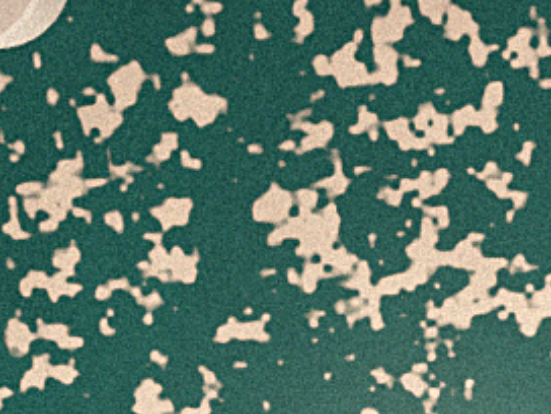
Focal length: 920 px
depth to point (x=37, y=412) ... 9.5 in
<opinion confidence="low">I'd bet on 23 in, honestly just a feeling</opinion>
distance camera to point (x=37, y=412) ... 9.5 in
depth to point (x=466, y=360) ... 9.3 in
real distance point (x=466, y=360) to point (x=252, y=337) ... 2.2 in
